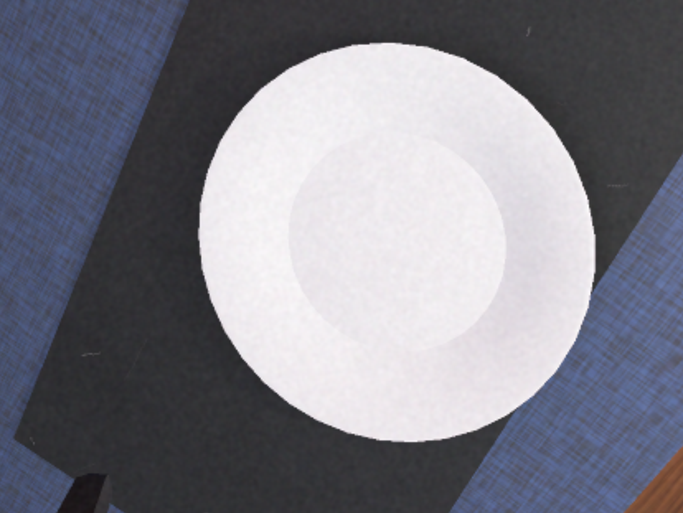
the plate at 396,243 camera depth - 45.2 cm.
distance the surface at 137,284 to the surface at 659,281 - 29.9 cm.
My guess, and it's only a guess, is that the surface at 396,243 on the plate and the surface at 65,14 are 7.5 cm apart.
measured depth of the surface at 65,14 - 48.9 cm.
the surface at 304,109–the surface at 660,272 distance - 20.1 cm.
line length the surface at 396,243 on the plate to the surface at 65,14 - 23.3 cm.
